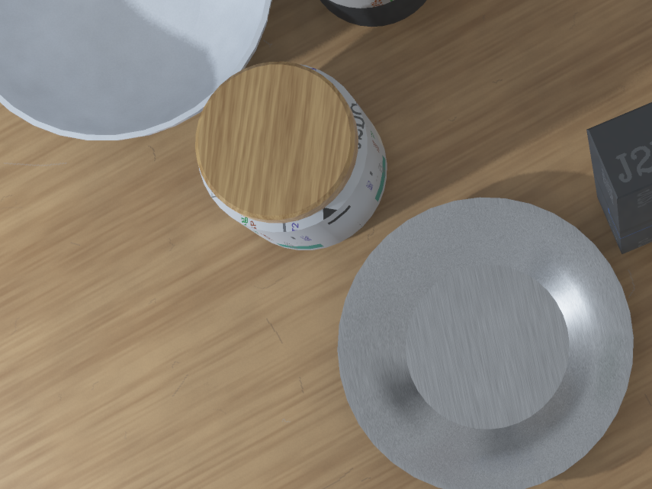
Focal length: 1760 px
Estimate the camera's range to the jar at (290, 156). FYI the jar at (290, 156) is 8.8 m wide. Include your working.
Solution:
8.8 m can't be right, so I'll go by the picture.
True size ≈ 8.8 cm
Endpoints: (223, 210), (356, 103)
Size in the image = sqrt((356 - 223)^2 + (210 - 103)^2) = 171 px
Depth = focal length * true size / size in the image = 1760 * 8.8 / 171 = 90.6 cm
